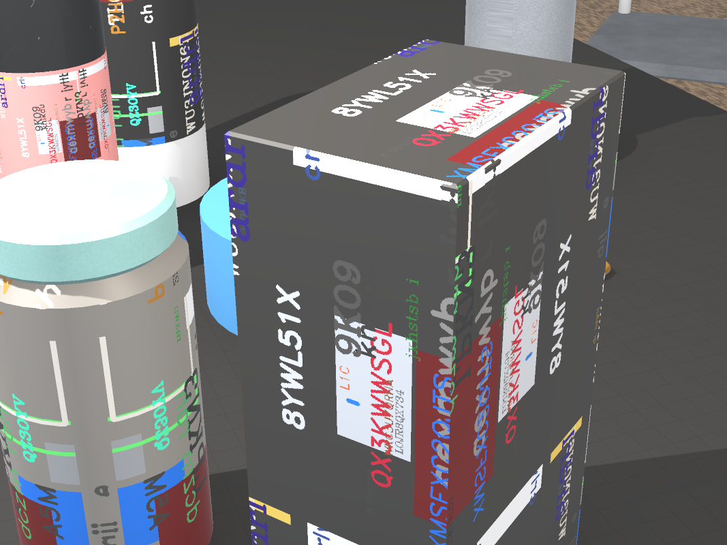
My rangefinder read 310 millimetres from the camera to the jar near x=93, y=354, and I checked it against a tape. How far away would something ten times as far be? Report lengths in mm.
3100 millimetres

